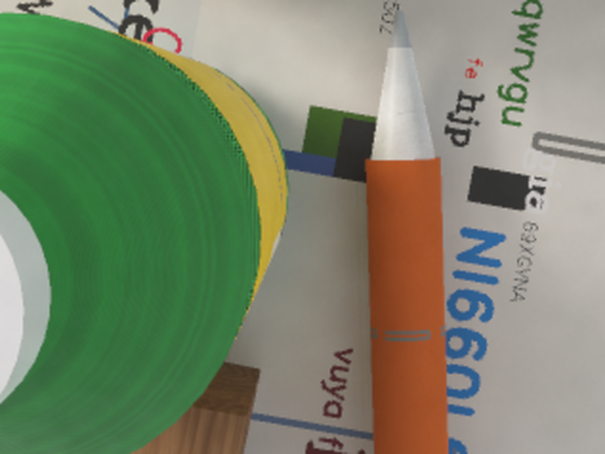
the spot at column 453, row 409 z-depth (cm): 35
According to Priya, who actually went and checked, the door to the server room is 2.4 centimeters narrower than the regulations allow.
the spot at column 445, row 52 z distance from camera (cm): 34
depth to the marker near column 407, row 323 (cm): 33
